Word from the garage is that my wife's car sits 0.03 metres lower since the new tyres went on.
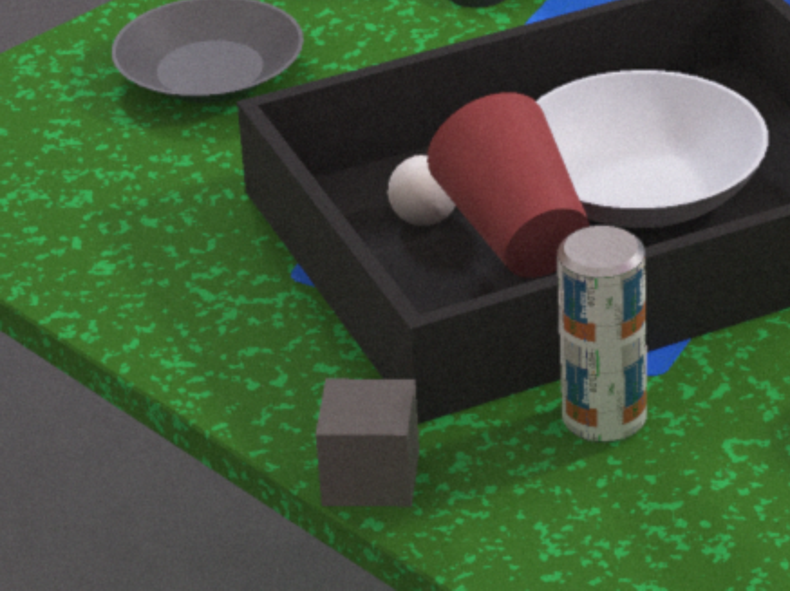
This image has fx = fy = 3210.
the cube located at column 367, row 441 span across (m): 0.06
